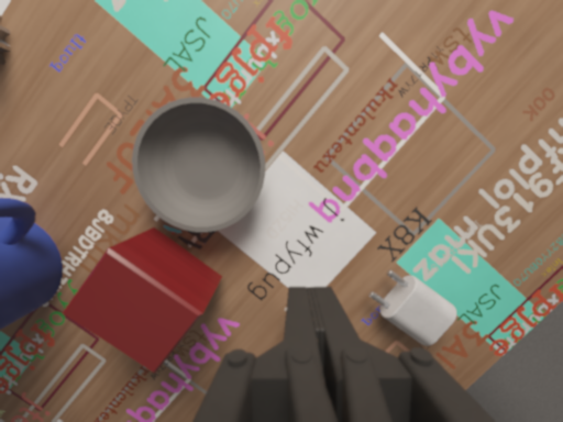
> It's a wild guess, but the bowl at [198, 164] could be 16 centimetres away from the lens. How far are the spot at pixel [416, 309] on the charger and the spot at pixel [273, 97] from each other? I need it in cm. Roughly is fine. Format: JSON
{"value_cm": 16}
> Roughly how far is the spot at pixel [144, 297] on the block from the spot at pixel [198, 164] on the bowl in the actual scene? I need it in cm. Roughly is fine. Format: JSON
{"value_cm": 8}
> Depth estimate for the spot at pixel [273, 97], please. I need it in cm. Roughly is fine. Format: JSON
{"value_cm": 17}
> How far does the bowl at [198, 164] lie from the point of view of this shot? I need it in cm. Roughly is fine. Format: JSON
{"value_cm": 17}
